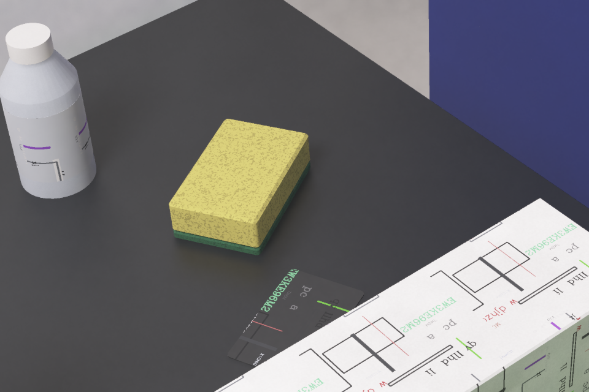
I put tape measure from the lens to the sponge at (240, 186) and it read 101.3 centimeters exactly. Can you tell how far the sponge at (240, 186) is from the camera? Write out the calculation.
Distance from the camera = 101.3 cm (your figure)
No estimate is needed, so the answer is 101.3 cm.
